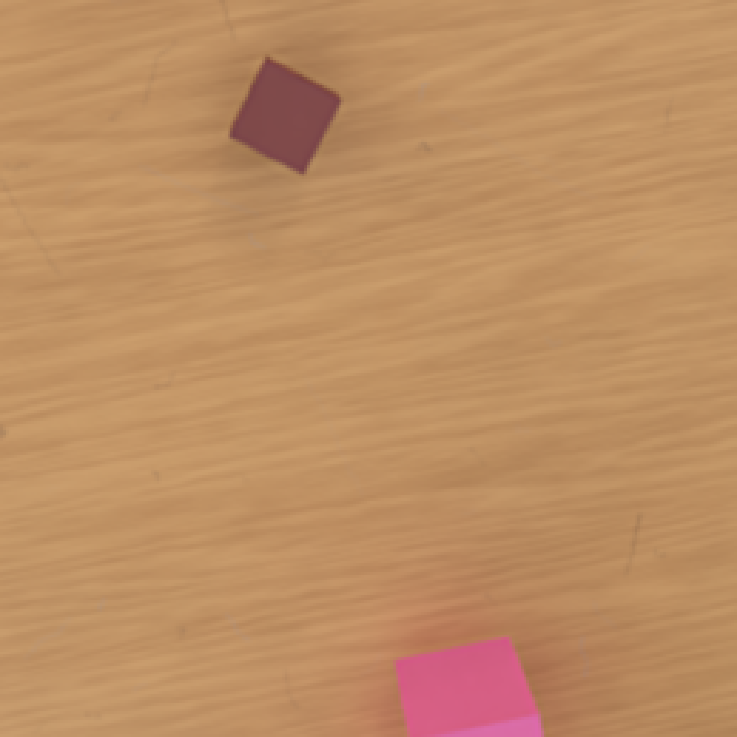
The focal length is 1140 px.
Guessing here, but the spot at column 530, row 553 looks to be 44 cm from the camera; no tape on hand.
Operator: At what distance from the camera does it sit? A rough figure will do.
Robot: 36 cm
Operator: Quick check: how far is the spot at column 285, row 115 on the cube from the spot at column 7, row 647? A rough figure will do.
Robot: 19 cm
